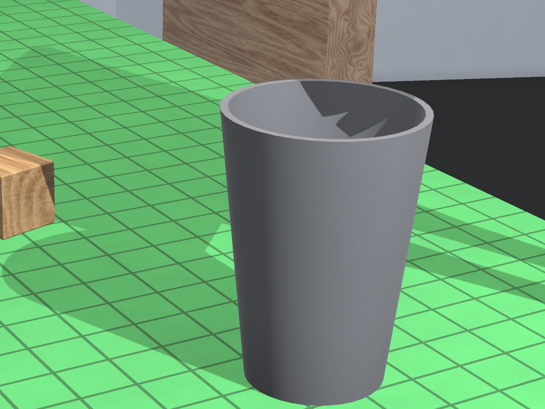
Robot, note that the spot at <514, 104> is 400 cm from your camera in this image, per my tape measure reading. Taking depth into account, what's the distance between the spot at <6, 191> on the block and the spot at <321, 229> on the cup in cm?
23 cm.

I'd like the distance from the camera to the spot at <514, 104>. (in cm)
400 cm.

